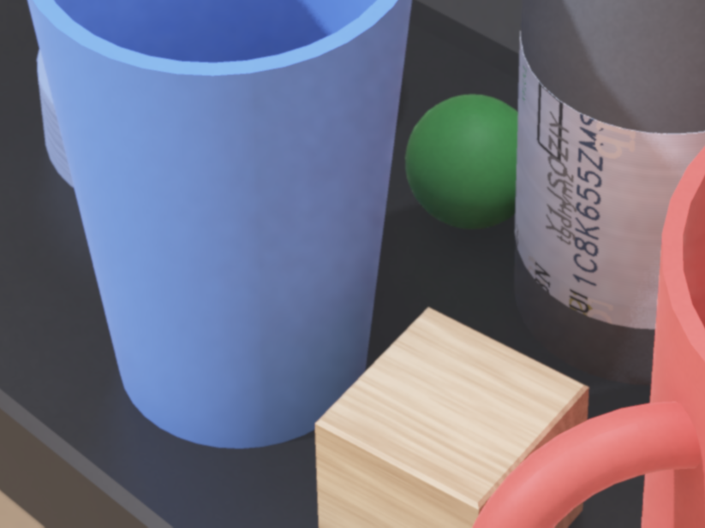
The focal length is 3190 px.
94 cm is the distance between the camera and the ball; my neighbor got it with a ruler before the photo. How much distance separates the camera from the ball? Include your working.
Distance from the camera = 94.0 cm (given)
There's nothing to calculate: the depth is 94.0 cm.
